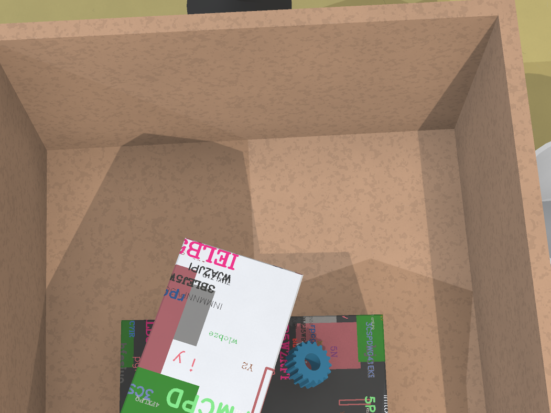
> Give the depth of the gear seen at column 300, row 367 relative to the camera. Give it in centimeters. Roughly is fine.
Looks like 66 centimetres.
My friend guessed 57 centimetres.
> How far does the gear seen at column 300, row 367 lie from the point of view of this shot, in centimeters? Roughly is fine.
Its depth is about 66 centimetres.
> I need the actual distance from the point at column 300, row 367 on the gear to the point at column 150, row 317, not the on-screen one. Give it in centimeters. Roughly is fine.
About 14 centimetres apart.
